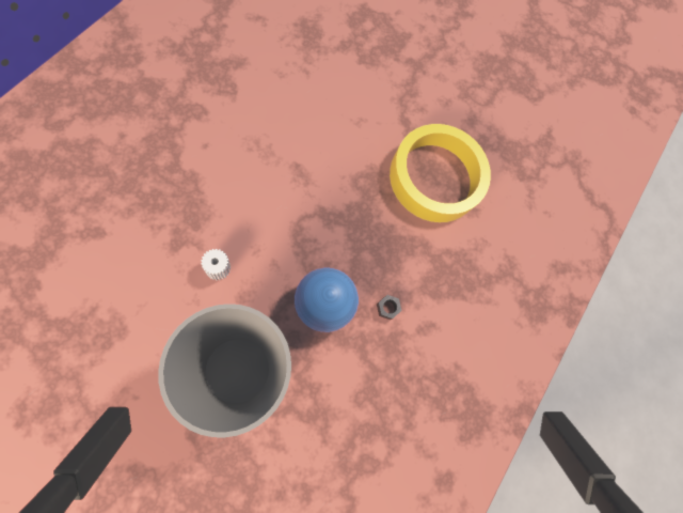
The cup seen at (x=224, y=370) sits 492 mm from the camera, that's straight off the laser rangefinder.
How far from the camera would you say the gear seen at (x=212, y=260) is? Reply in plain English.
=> 503 mm.
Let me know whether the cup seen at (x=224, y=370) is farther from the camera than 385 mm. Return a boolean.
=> true
